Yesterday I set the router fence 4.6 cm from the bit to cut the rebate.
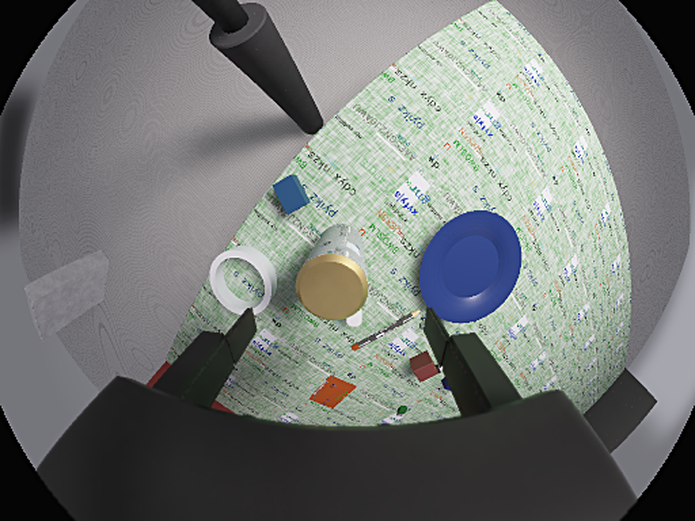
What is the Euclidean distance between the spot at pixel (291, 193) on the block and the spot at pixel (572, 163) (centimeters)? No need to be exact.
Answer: 44 cm
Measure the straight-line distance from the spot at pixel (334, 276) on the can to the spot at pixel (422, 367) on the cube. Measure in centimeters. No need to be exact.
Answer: 25 cm
